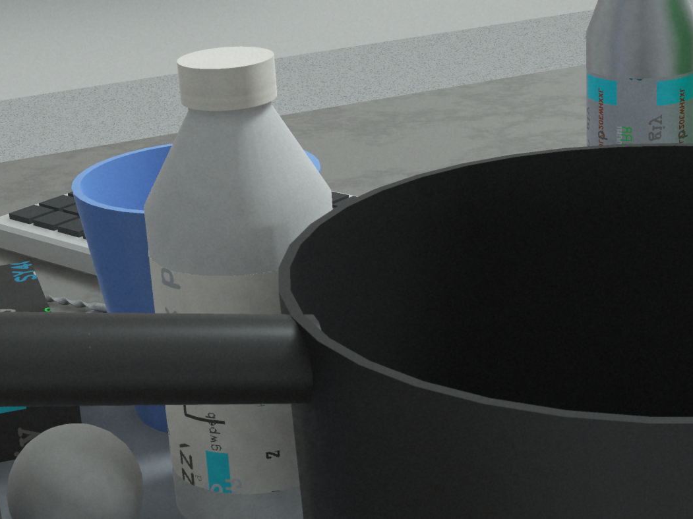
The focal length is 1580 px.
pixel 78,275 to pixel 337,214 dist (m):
0.327
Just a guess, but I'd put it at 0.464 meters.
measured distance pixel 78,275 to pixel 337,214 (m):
0.327
